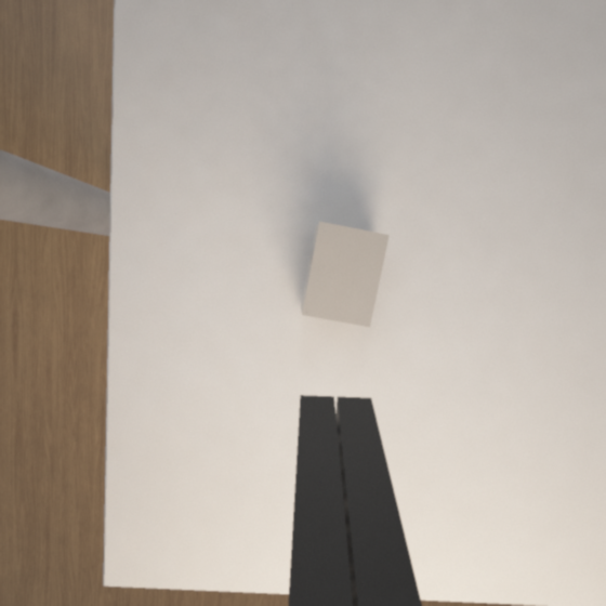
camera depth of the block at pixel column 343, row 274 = 20.4 centimetres
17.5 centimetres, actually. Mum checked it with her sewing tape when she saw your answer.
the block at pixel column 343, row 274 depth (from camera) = 17.5 centimetres
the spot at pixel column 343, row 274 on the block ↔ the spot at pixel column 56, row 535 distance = 130.6 centimetres
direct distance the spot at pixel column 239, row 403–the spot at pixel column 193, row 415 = 2.9 centimetres
